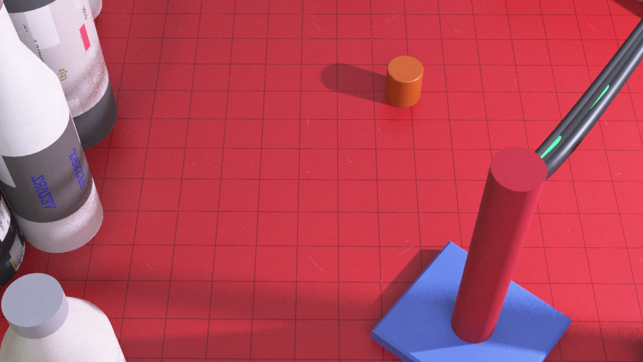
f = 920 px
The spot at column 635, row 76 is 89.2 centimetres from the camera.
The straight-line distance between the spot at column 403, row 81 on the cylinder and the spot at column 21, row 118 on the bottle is 34.9 centimetres.
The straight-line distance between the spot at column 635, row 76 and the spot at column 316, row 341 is 41.5 centimetres.
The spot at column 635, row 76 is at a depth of 89.2 centimetres.
